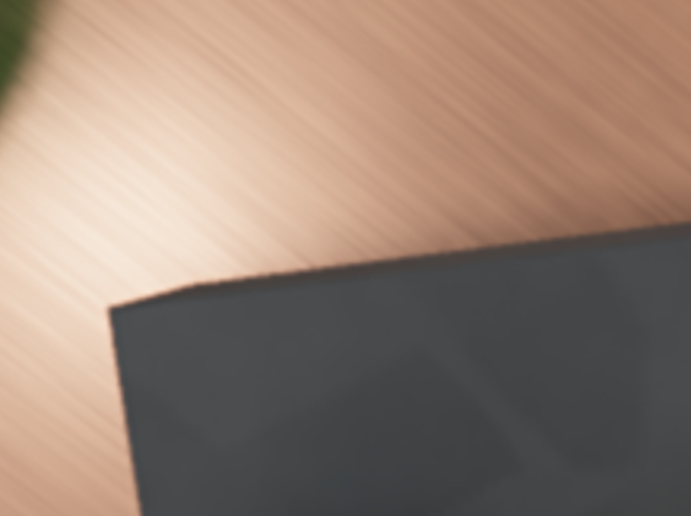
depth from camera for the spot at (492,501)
around 5.7 inches
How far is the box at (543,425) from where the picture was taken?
around 5.6 inches
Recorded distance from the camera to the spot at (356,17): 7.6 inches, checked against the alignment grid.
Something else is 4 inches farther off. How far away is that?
11.6 inches
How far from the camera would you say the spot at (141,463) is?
around 5.9 inches
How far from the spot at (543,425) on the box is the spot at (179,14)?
around 4.6 inches
